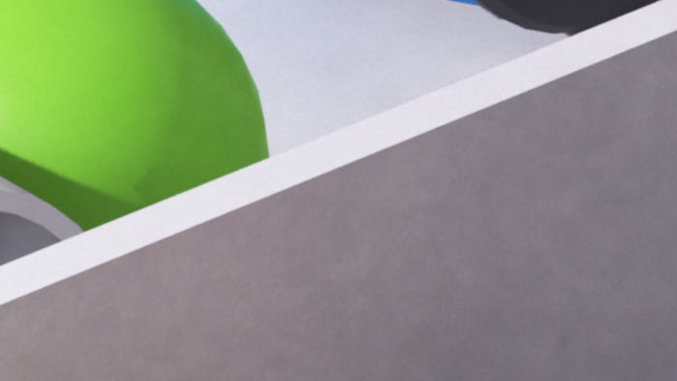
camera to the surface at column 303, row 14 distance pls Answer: 101.9 cm
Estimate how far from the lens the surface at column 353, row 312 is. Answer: 85.9 cm
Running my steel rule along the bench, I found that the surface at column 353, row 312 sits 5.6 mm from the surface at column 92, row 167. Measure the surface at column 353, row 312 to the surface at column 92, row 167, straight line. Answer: It looks closer to 5.6 cm, so I'd double-check that 5.6 mm.
